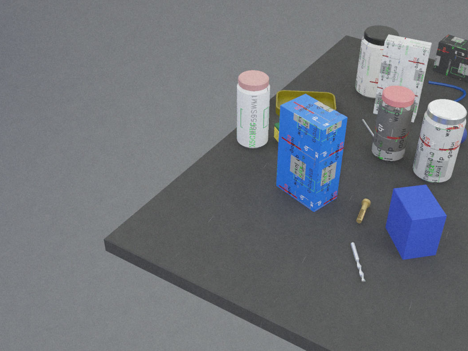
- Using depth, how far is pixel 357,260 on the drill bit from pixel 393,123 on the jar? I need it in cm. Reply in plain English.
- My estimate is 29.8 centimeters.
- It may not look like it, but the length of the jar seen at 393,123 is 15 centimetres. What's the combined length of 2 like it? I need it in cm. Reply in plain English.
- That comes to 30 centimeters.
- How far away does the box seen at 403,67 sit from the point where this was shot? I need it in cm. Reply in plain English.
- The camera is 127.2 centimeters from the box seen at 403,67.
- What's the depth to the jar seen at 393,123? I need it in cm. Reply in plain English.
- The depth is 115.7 centimeters.
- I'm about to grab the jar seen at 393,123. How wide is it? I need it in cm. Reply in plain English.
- 6.5 centimeters wide.
